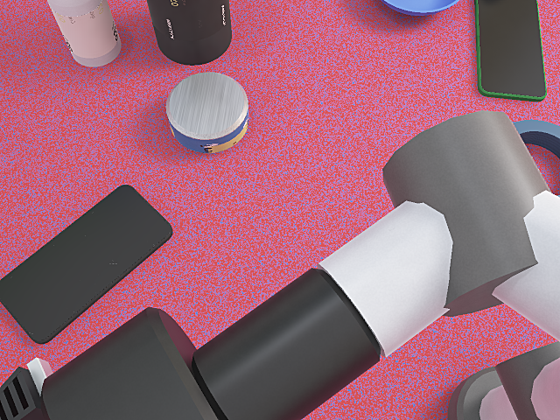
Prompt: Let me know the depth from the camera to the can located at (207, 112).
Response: 592 mm

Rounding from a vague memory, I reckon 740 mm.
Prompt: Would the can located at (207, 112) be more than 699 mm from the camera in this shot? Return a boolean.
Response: false

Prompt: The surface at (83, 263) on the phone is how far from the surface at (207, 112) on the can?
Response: 193 mm

